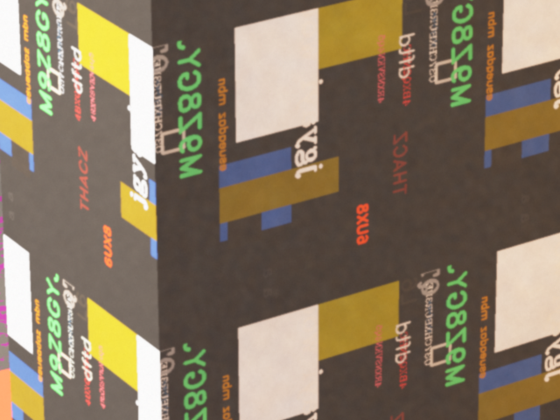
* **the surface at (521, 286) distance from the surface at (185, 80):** 0.088 metres.
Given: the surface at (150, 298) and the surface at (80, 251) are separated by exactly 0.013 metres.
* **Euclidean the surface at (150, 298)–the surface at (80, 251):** 0.013 metres.
